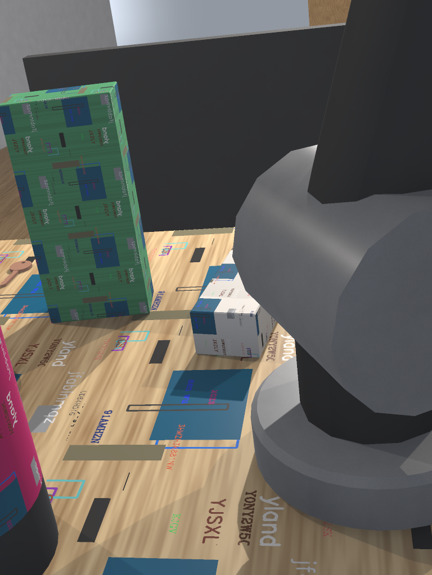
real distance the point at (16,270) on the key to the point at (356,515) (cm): 46
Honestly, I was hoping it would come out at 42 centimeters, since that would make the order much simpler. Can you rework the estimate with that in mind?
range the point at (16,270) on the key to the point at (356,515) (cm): 46
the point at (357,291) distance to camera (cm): 32
